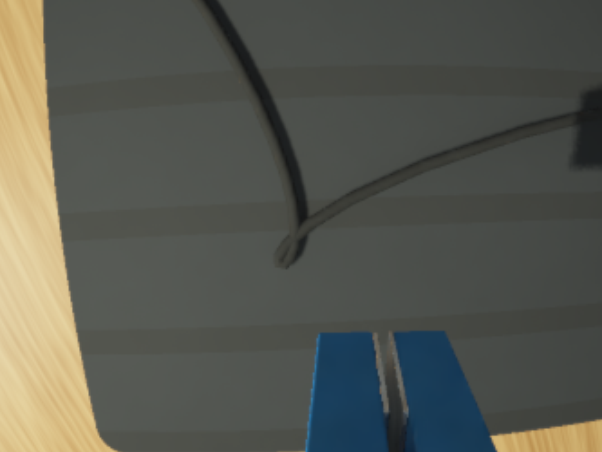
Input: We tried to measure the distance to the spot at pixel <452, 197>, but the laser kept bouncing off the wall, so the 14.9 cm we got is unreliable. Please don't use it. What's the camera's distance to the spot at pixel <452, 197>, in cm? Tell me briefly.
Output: About 18.7 cm.
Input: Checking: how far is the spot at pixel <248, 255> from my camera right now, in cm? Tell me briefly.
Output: Somewhere near 18.9 cm.
